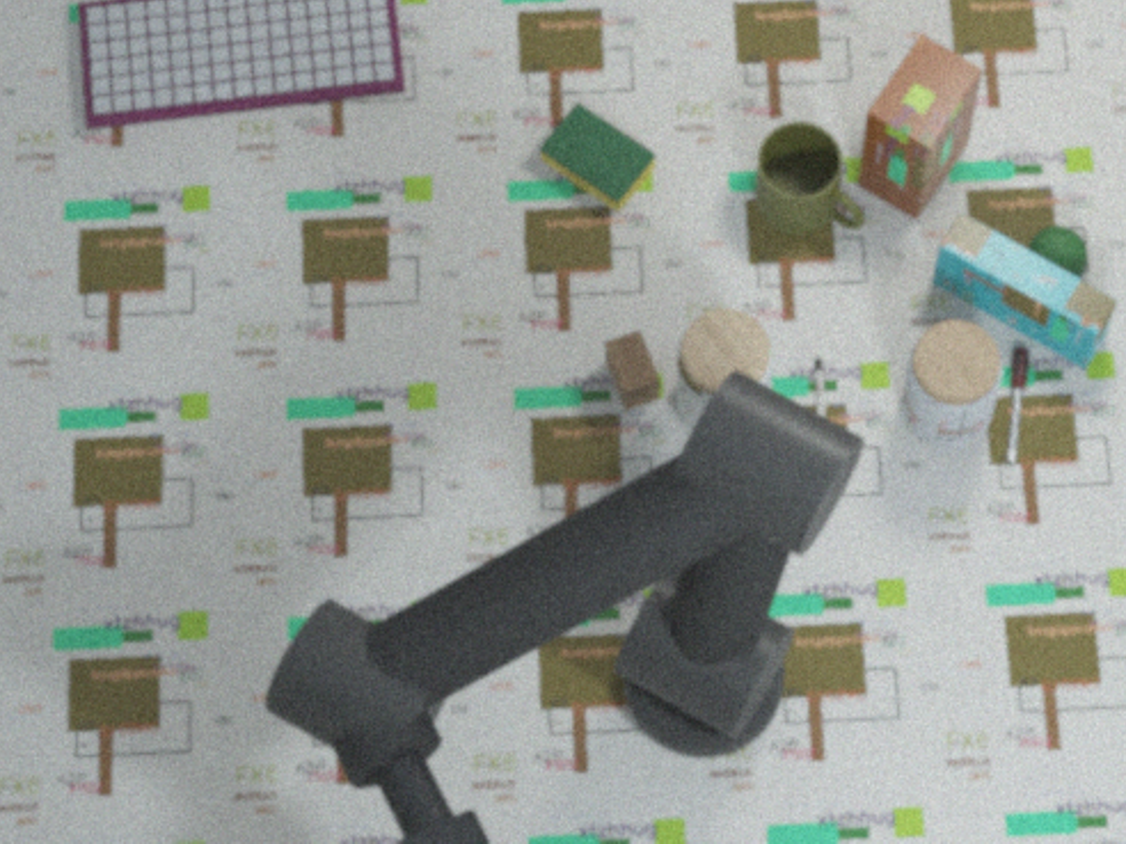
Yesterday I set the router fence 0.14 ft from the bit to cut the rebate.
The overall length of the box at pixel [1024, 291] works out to 0.5 ft.
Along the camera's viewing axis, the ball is 9.7 ft out.
